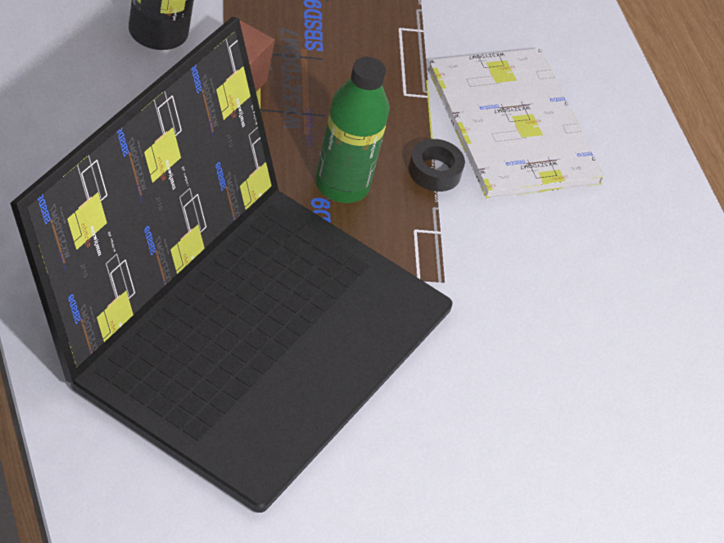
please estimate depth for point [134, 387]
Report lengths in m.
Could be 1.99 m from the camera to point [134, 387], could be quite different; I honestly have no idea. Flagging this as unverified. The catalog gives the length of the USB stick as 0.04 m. About 2.01 m
